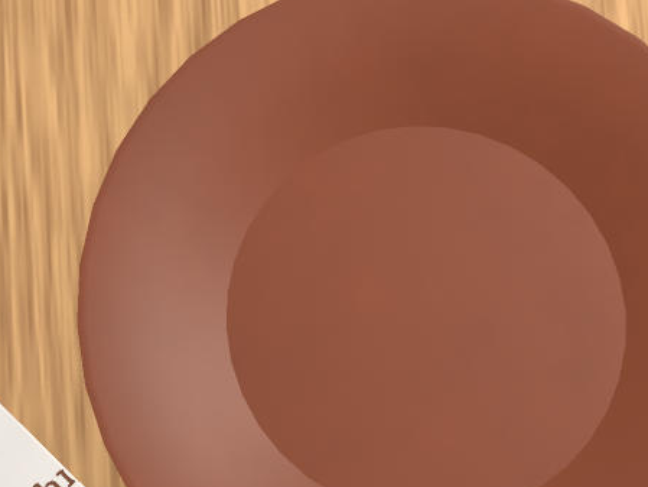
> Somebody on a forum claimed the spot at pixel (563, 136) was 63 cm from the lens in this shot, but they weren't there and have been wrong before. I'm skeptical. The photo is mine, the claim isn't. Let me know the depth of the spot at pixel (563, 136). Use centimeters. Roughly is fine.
72
